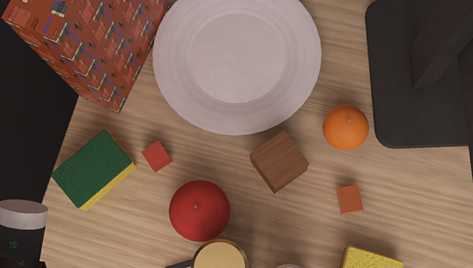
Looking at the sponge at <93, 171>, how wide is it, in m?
0.094
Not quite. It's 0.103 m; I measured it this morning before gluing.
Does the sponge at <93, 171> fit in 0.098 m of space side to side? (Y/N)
N.
